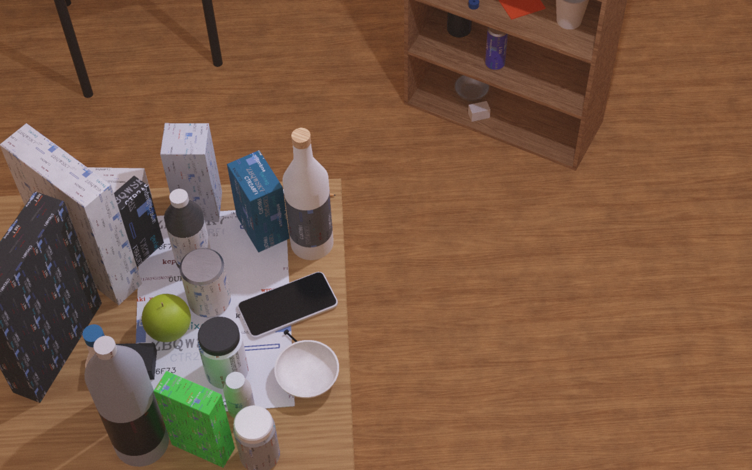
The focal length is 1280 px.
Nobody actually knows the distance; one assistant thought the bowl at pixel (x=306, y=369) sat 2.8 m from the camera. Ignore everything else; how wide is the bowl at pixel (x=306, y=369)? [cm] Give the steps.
Distance ≈ 210.2 cm
Edge pixels: (274, 369), (338, 369)
Apparent size = 338 − 274 = 64 px
Actual size = distance × apparent size ÷ focal length = 210.2 × 64 ÷ 1280 = 10.5 cm
